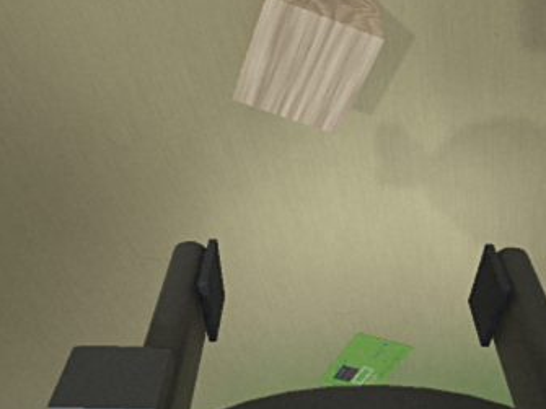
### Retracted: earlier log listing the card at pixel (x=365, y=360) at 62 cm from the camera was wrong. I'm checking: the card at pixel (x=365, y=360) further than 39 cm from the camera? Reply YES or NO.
YES

